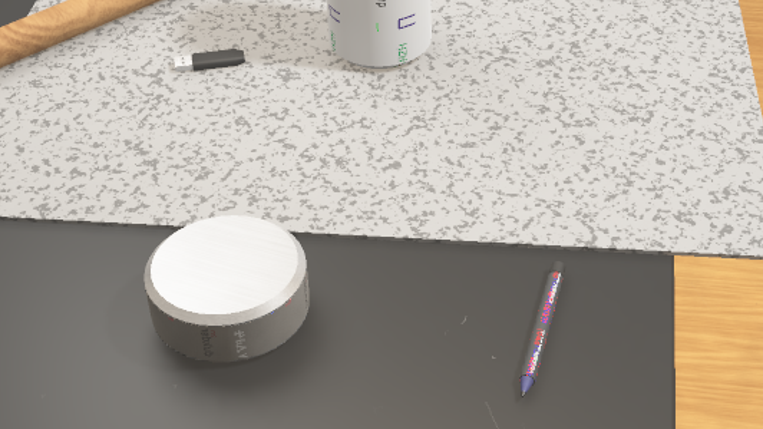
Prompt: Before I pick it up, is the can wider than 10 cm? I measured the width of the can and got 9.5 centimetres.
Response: no

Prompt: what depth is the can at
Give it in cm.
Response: The can sits 74.2 cm from the camera.

